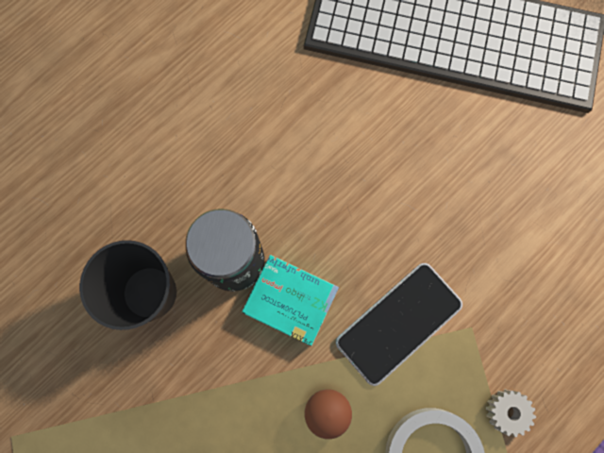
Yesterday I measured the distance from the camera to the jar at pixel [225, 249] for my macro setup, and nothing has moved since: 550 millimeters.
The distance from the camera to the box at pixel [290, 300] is 642 millimeters.
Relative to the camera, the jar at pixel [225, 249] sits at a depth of 550 millimeters.
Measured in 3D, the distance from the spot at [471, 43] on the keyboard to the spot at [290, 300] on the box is 378 millimeters.
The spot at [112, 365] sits 652 millimeters from the camera.
